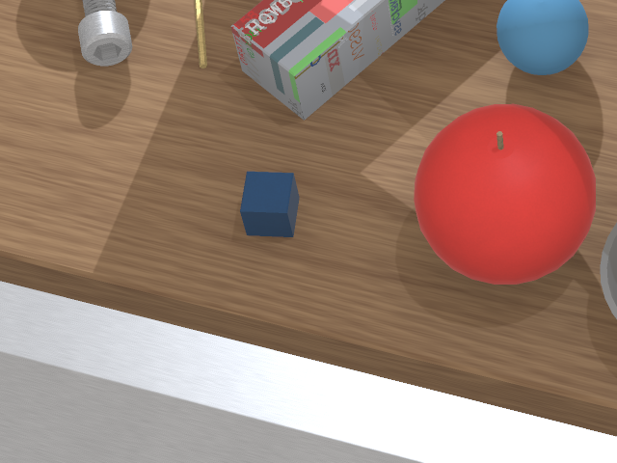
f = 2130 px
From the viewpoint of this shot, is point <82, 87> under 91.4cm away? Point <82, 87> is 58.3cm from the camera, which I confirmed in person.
yes
